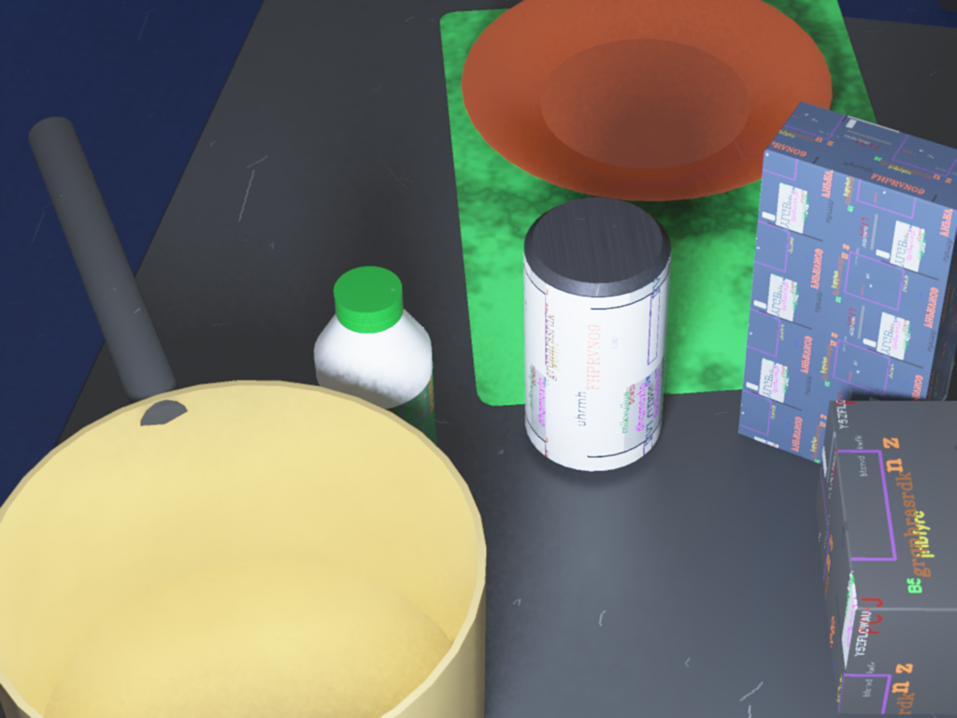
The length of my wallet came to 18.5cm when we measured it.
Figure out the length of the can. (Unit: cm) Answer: 13.3cm.
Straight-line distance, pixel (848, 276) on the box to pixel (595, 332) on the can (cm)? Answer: 11.3cm.
